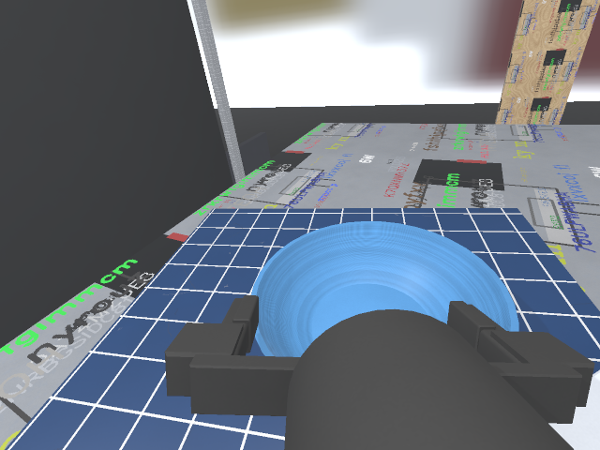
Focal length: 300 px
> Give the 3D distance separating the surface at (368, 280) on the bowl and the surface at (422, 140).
33.1cm
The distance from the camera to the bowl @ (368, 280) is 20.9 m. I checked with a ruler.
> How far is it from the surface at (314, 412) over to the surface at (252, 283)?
17.5cm
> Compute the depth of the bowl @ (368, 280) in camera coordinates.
About 20.9cm, going by the photo. Is 20.9 m a typo?
